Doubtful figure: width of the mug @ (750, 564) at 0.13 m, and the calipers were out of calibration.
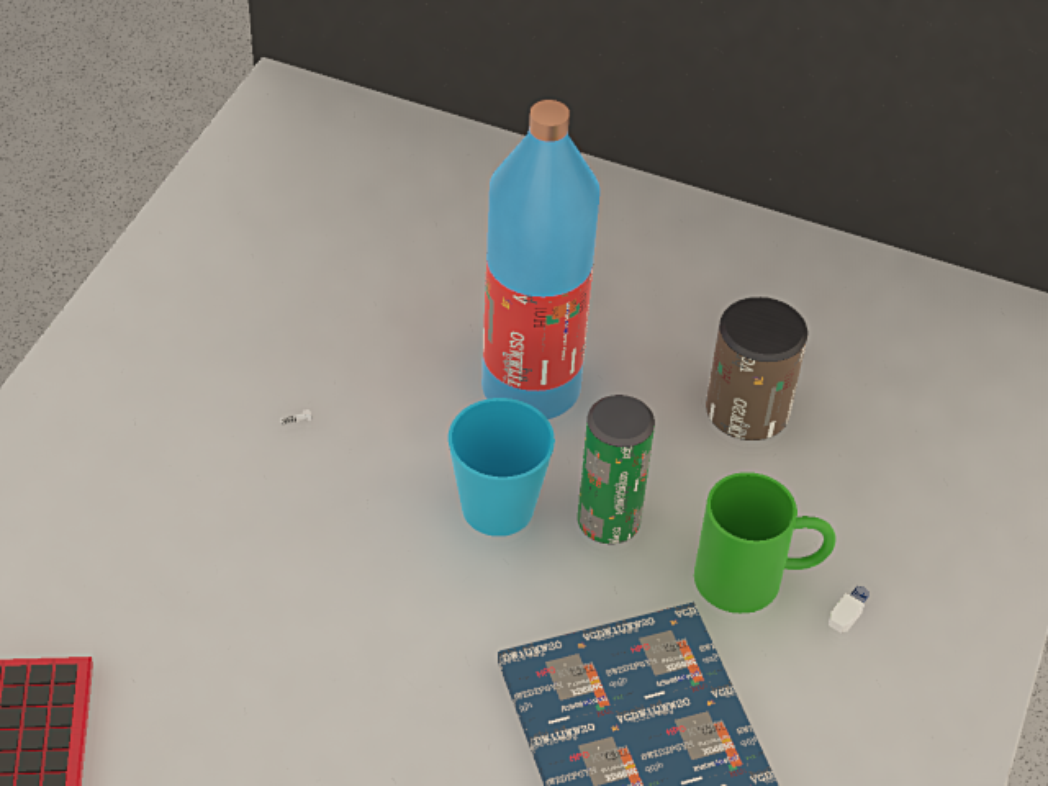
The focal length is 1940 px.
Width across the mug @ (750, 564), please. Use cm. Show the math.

Depth ≈ 154.2 cm
Edges: (700, 591), (794, 497)
Span in the image = √((794 − 700)² + (591 − 497)²) = 133 px
True span = depth × span in the image ÷ focal length = 154.2 × 133 ÷ 1940 = 10.6 cm
